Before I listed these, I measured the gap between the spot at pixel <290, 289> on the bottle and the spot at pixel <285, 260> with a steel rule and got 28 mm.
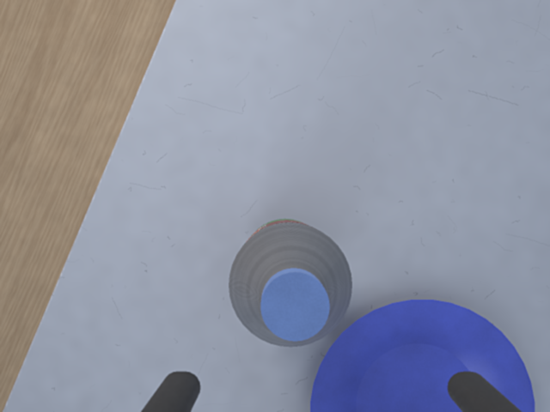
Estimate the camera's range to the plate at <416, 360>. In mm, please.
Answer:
~368 mm.
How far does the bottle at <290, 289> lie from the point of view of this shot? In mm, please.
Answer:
~193 mm.
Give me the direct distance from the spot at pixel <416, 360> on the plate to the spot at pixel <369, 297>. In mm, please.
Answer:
~65 mm.
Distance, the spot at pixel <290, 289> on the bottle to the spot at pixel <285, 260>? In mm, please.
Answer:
28 mm.
